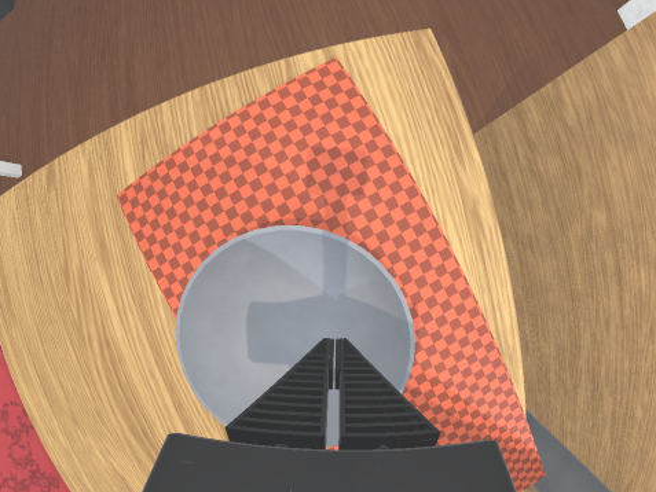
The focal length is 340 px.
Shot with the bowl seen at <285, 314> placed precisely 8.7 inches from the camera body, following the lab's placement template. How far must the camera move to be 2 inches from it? 6.7 inches.
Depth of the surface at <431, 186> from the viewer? 8.7 inches.
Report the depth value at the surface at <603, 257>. 16.6 inches.
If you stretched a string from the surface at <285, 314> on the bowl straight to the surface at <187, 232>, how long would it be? 3.5 inches.
